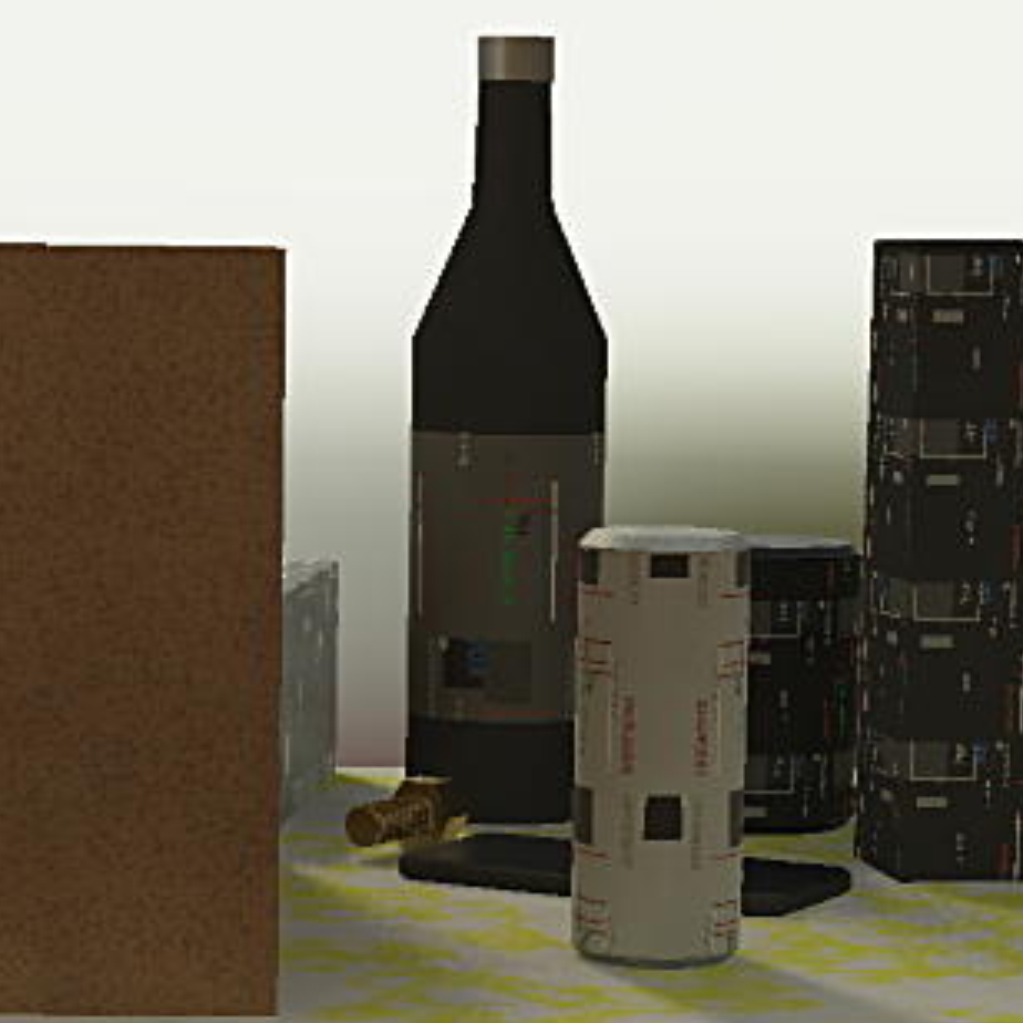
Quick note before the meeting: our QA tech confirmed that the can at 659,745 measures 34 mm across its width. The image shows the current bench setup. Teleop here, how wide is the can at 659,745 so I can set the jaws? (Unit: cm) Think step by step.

True span ~ 3.4 cm (given)
There's nothing to calculate: the width is 3.4 cm.
